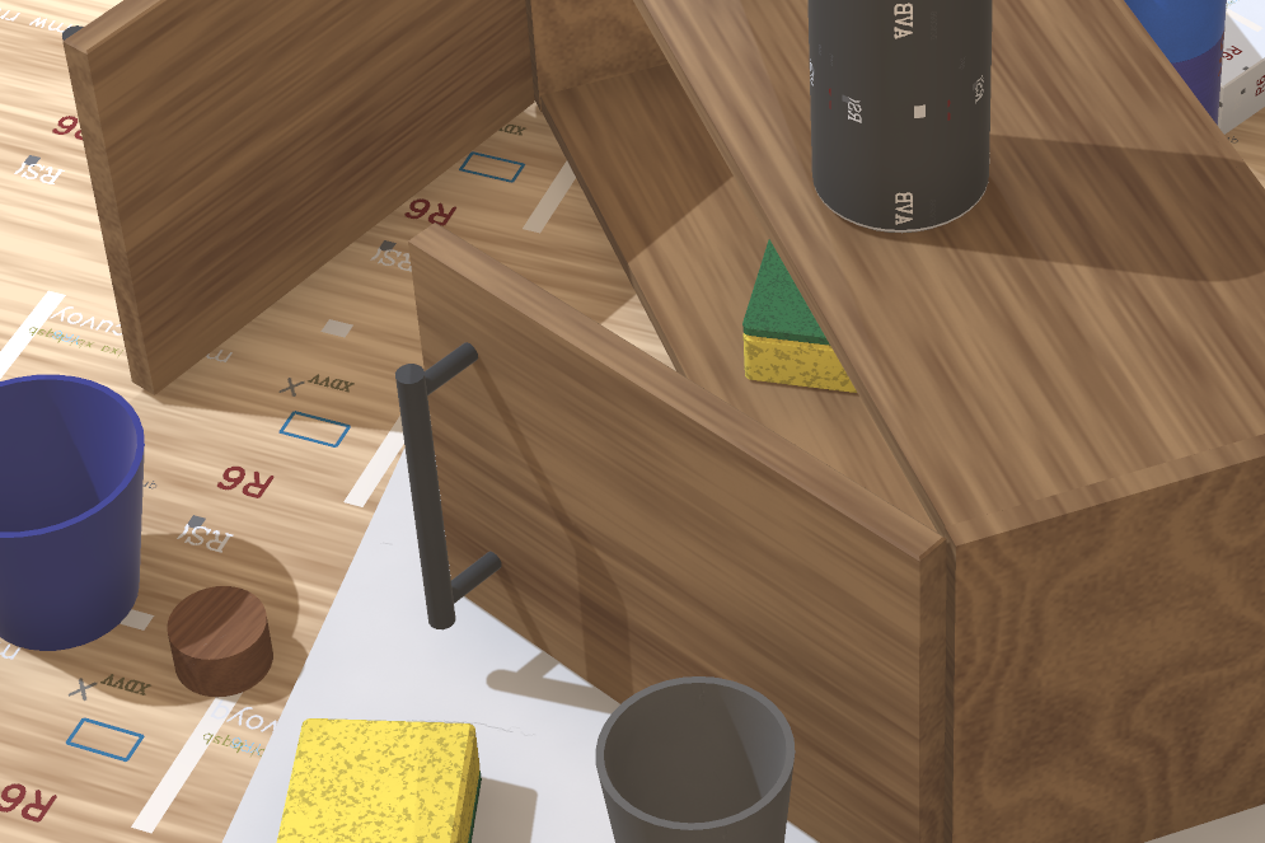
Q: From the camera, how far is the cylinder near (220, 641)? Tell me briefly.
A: It's 138cm away.
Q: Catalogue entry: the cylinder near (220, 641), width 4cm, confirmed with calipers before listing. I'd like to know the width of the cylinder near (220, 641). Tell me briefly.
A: 4cm wide.
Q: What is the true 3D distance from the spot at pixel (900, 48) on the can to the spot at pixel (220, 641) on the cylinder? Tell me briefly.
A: It comes to 40cm.
